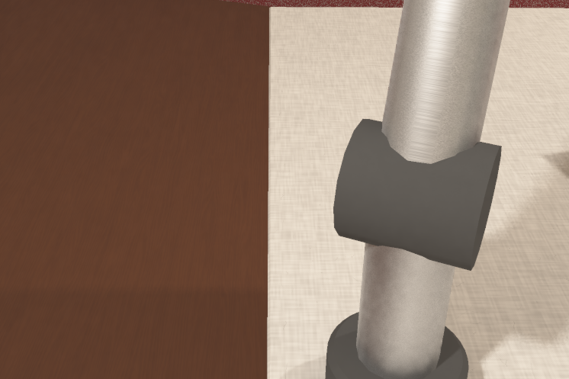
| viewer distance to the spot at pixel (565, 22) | 103.7 centimeters |
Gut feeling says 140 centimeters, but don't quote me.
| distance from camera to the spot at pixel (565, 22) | 103.7 centimeters |
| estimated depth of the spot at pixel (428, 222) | 35.2 centimeters |
